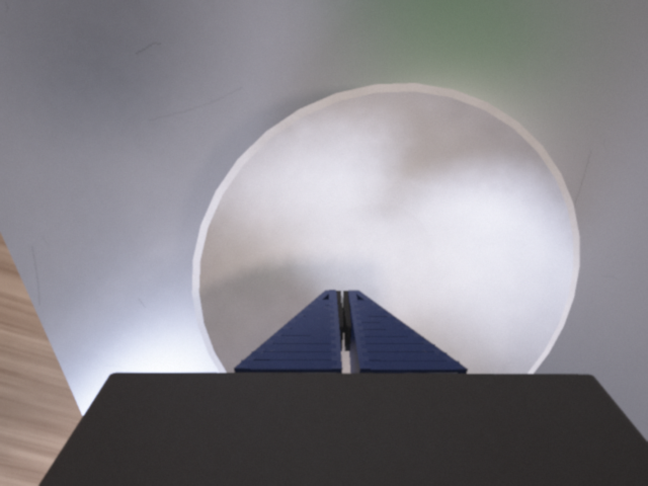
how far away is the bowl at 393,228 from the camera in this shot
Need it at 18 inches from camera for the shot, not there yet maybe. roughly 7.4 inches
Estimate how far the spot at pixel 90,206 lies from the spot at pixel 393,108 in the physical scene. roughly 6.4 inches
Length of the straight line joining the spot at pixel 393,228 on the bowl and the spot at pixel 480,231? roughly 1.9 inches
